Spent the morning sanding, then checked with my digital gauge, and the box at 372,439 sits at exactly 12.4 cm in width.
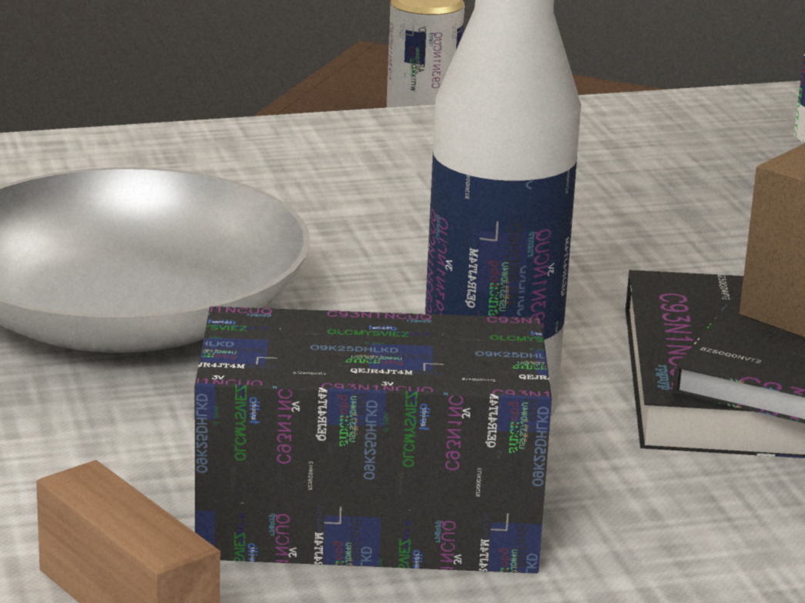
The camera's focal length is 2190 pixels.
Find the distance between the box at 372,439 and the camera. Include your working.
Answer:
Physical size ≈ 12.4 cm, as given
Opposite edges: (195, 431), (547, 446)
Apparent size = √((547 − 195)² + (446 − 431)²) = 352 px
Depth = focal length × physical size ÷ apparent size = 2190 × 12.4 ÷ 352 = 77.1 cm
